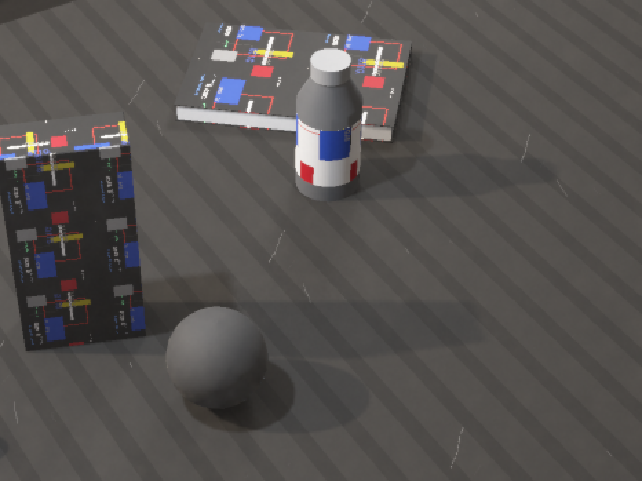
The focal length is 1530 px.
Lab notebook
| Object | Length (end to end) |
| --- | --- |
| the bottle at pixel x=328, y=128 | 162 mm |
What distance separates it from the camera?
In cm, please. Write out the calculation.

Real size: about 16.2 cm (from the question)
Endpoints: (329, 48), (329, 200)
Size in pixels = 200 - 48 = 152 px
Distance = focal length * real size / size in pixels = 1530 * 16.2 / 152 = 163.1 cm
